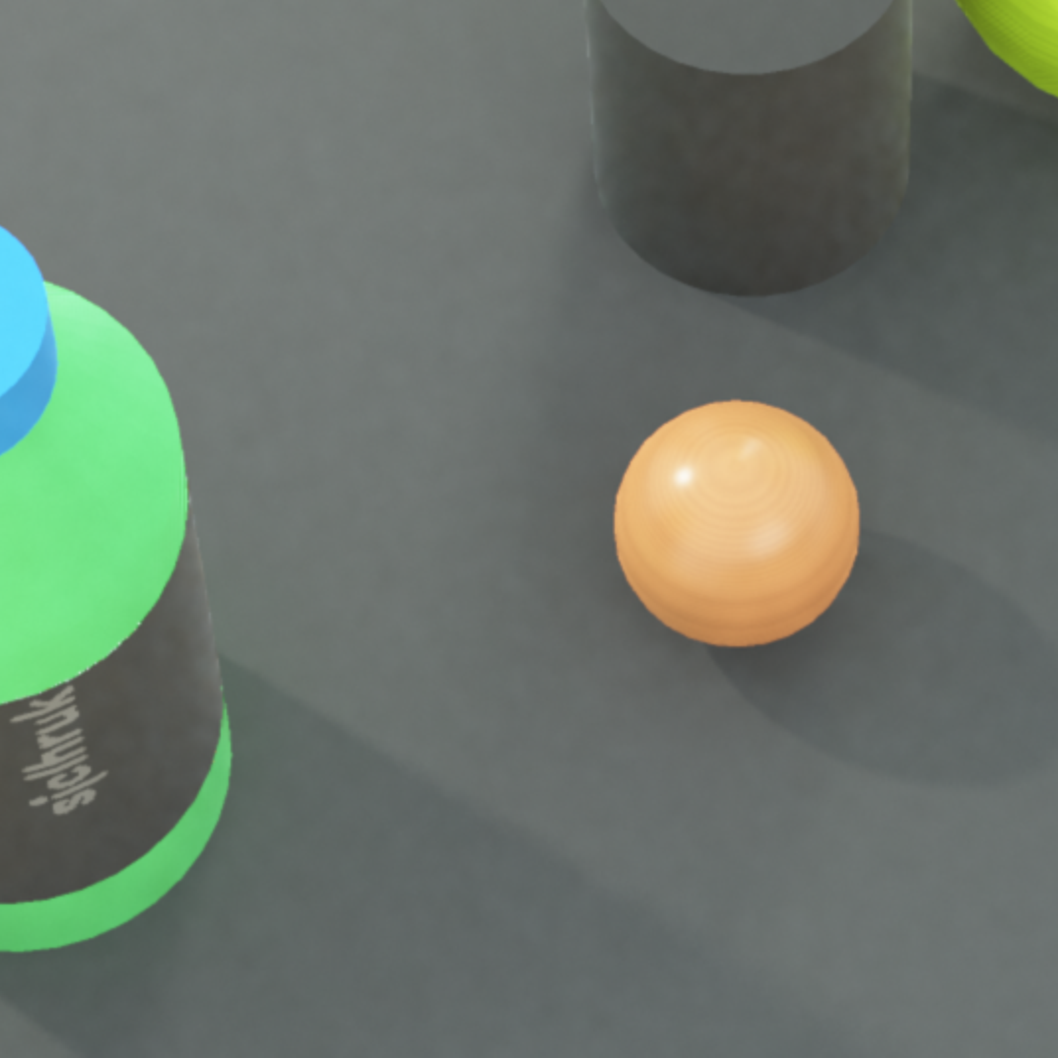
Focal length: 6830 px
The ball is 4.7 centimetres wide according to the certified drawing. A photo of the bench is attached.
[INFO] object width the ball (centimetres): 4.7
